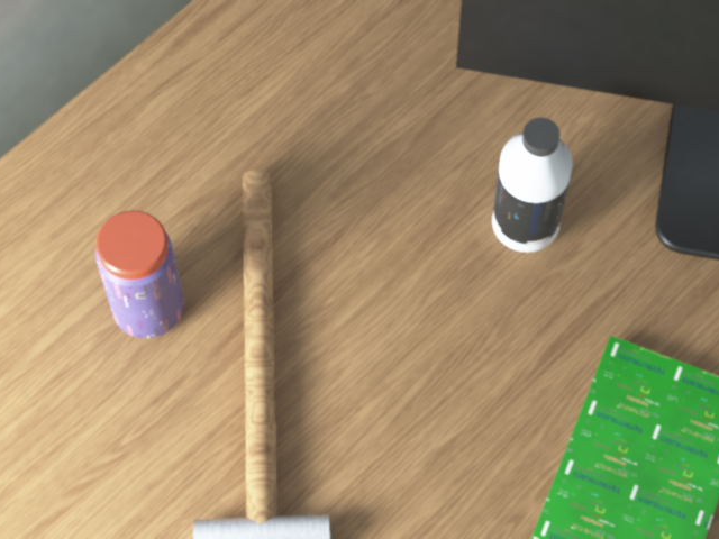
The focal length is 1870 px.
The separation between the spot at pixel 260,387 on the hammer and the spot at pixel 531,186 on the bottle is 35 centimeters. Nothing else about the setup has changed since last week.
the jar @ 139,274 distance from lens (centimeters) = 186
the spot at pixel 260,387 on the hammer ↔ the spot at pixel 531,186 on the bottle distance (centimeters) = 35
